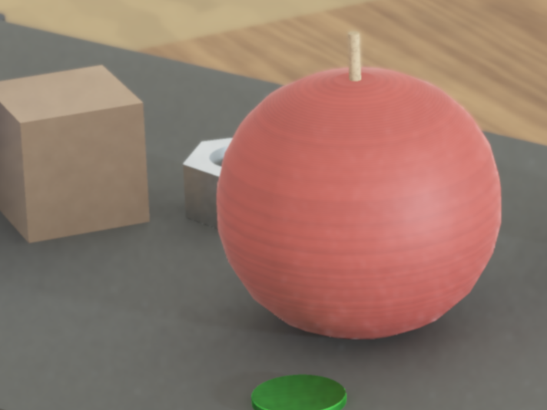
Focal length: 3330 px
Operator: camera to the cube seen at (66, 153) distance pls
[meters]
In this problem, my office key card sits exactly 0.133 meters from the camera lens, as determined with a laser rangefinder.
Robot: ~0.761 meters
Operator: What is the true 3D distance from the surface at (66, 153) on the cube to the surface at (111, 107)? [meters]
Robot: ~0.015 meters
